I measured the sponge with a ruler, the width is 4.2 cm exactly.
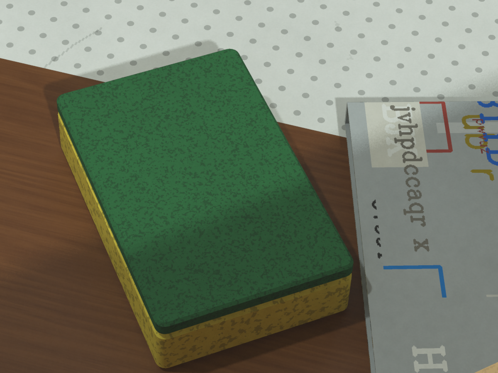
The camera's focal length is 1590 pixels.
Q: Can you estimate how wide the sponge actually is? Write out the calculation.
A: Physical size ≈ 4.2 cm (as stated)
No estimate is needed, so the answer is 4.2 cm.
